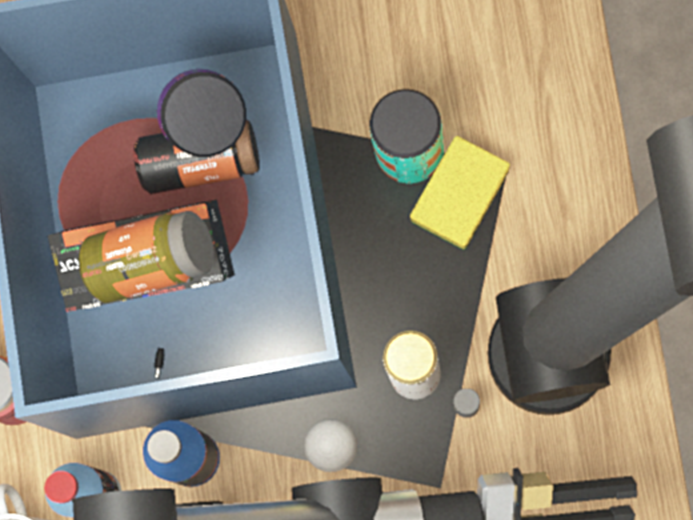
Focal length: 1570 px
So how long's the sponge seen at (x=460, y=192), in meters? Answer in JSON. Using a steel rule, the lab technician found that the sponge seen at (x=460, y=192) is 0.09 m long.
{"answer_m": 0.09}
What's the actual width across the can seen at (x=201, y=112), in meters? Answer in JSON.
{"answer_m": 0.07}
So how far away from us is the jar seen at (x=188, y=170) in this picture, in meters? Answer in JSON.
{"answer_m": 1.36}
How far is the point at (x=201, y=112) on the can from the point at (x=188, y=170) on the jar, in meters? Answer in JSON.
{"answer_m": 0.07}
